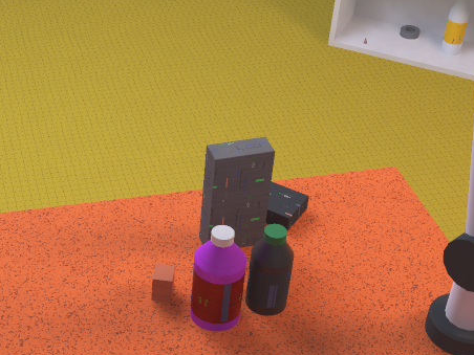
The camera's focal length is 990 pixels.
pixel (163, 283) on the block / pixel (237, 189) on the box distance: 0.18 m
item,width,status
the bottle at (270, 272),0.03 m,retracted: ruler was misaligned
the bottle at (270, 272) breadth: 0.05 m
